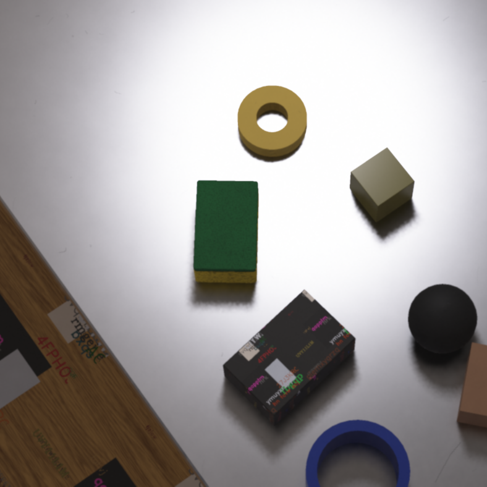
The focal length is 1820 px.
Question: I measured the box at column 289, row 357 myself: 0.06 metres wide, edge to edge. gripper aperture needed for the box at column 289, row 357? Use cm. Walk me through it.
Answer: Actual size ≈ 6.0 cm (given)
Answer: 6.0 cm
